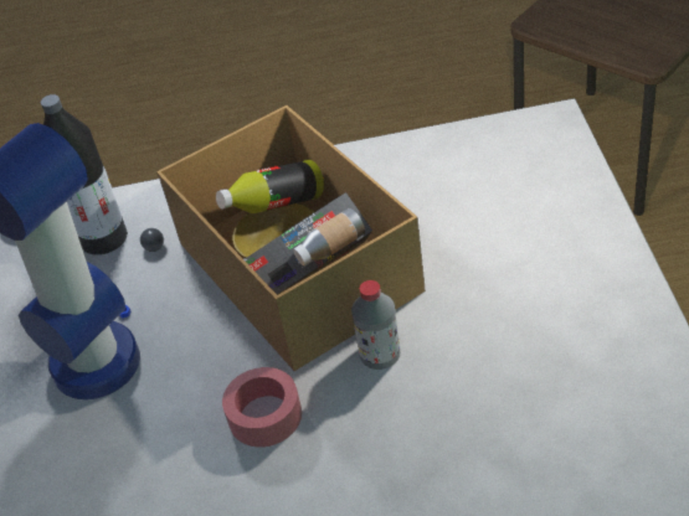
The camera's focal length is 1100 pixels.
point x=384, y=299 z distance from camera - 1.64 m
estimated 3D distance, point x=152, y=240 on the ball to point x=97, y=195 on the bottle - 0.12 m
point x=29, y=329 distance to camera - 1.68 m
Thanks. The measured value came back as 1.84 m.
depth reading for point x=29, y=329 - 1.84 m
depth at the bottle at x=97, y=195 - 2.07 m
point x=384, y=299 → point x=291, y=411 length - 0.24 m
